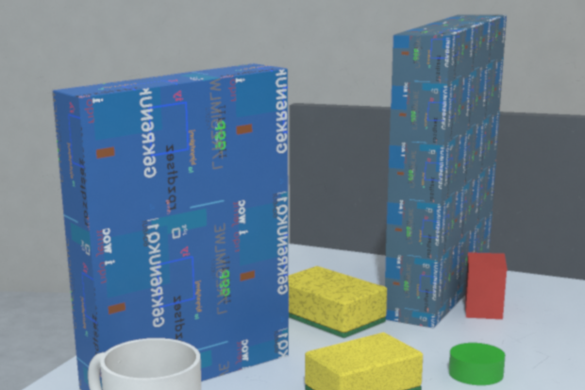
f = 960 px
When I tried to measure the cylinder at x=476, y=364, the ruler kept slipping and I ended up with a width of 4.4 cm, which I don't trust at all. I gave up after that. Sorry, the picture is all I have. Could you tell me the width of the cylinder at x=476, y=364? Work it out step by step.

Distance ~ 89.0 cm
Edge pixels: (449, 364), (504, 364)
Apparent span = 504 - 449 = 55 px
Physical span = distance * apparent span / focal length = 89.0 * 55 / 960 = 5.1 cm
